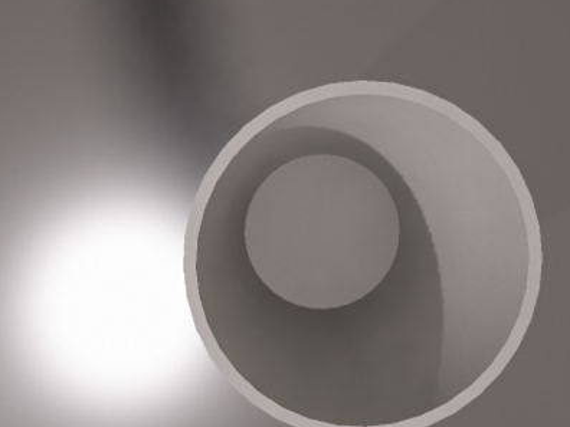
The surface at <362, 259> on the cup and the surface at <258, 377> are 8.9 cm apart.
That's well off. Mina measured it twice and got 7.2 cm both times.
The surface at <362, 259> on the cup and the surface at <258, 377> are 7.2 cm apart.
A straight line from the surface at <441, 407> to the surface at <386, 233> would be 7.5 cm long.
